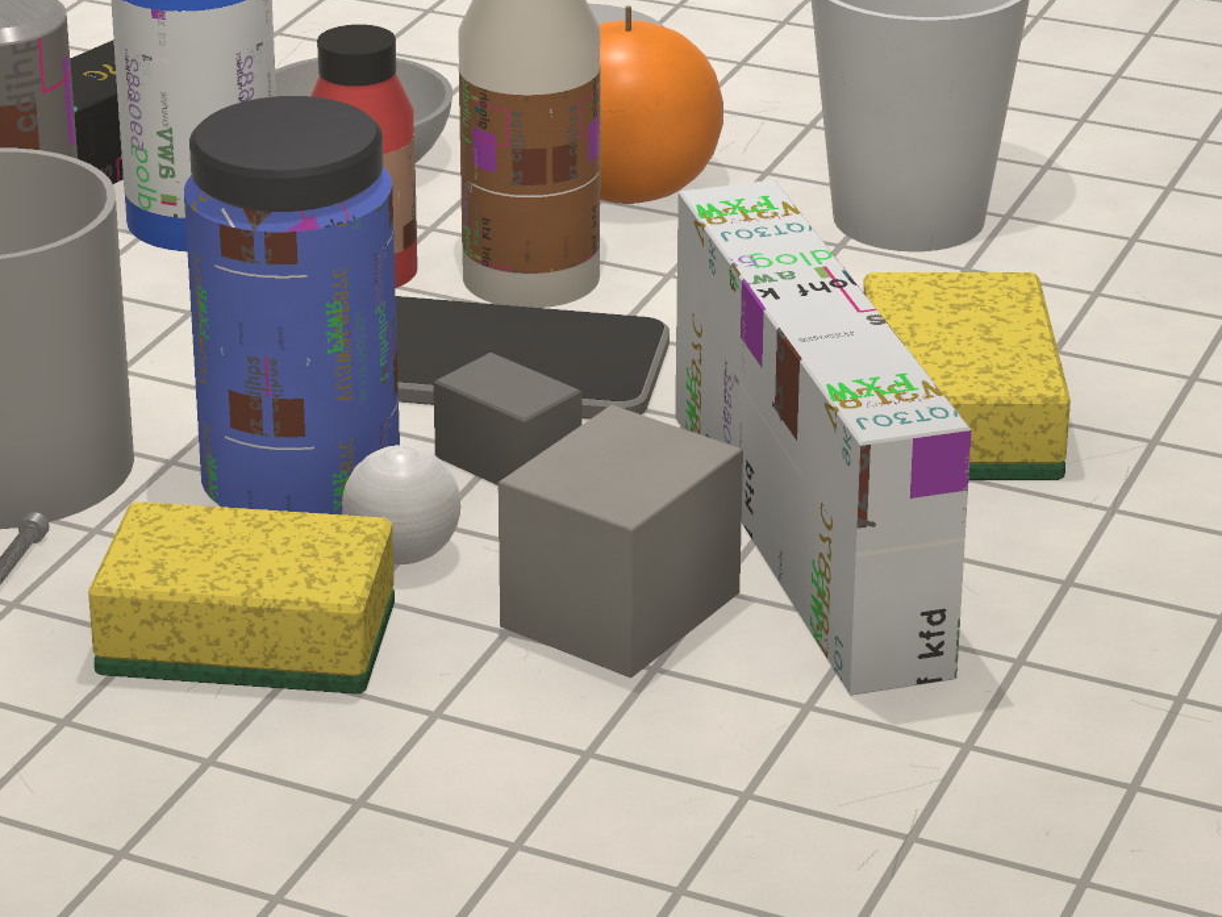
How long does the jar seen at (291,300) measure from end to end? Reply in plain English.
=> The overall length of the jar seen at (291,300) works out to 14 centimeters.
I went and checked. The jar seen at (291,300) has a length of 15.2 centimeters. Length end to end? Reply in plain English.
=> The span of the jar seen at (291,300) along its longest direction is 15.2 centimeters.
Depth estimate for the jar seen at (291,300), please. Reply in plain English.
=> In camera coordinates, the jar seen at (291,300) has a depth of 121.2 centimeters.
